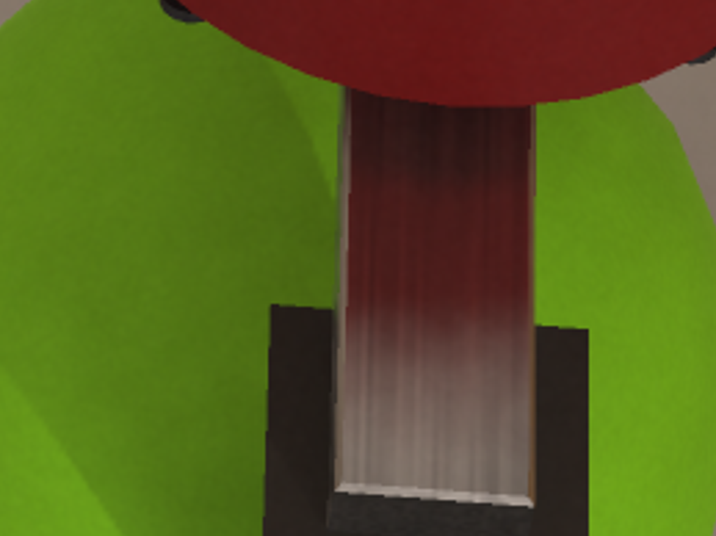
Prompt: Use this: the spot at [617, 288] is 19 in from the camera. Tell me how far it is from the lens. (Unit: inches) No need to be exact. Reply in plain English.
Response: Depth: 19 in.

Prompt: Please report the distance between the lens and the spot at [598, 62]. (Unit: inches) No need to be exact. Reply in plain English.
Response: The depth is 17 in.

